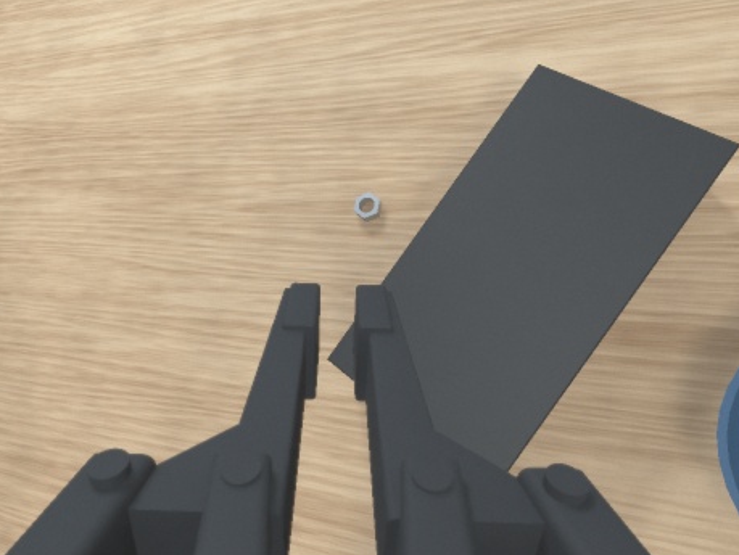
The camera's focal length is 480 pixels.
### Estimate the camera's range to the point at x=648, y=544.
roughly 20.3 cm

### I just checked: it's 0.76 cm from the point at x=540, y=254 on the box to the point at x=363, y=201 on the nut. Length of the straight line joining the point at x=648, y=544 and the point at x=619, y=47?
roughly 22.3 cm

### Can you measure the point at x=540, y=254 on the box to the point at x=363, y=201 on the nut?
It looks closer to 9.9 cm, so I'd double-check that 0.76 cm.

